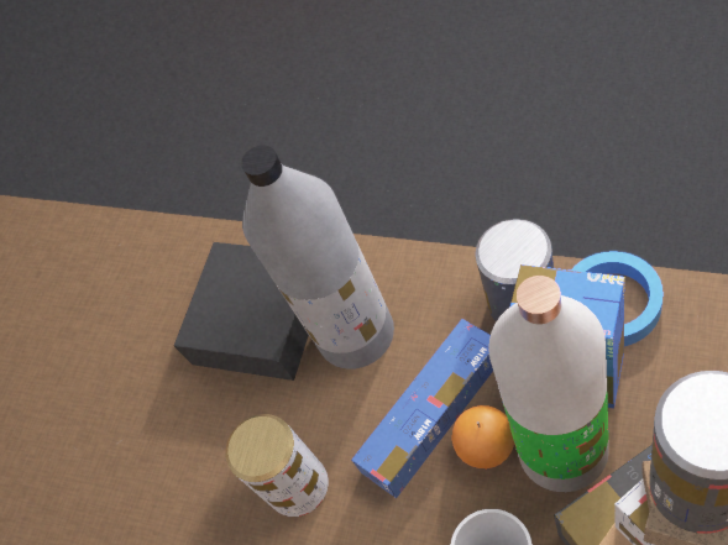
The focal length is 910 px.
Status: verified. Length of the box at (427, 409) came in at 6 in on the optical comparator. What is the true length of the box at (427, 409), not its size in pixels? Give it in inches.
6
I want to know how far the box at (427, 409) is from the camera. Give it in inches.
28.8
